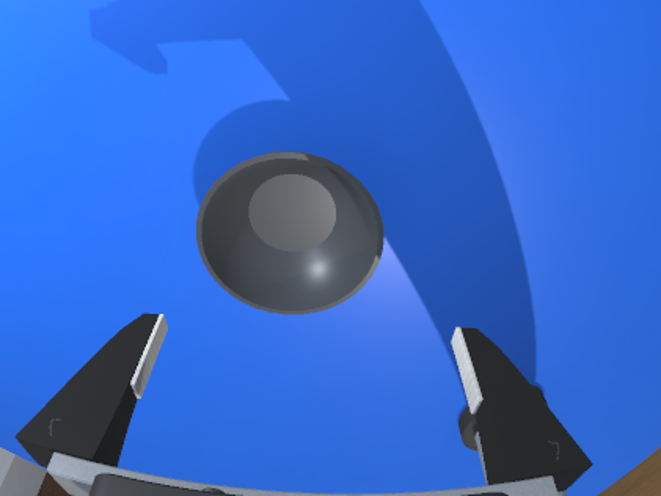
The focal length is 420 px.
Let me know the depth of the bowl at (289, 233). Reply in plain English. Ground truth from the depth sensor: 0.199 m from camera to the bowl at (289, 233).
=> Based on your figure, 0.199 m.
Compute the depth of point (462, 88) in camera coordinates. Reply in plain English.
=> 0.166 m from the camera.
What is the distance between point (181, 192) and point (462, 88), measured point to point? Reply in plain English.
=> I get 0.138 m.
